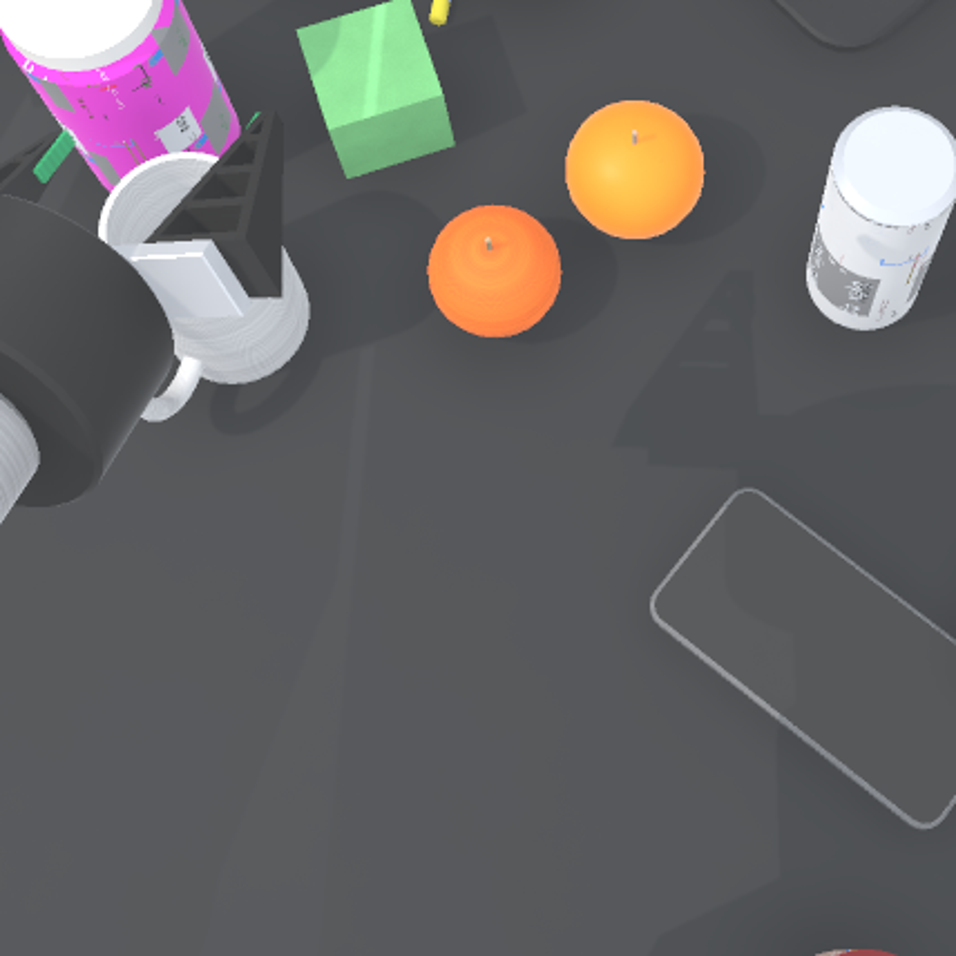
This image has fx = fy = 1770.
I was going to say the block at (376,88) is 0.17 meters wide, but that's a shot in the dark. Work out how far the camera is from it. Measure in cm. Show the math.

True size ~ 5.4 cm
Endpoints: (320, 105), (433, 69)
Size in the image = sqrt((433 - 320)**2 + (105 - 69)**2) = 119 px
Distance from the camera = focal length * true size / size in the image = 1770 * 5.4 / 119 = 80.3 cm
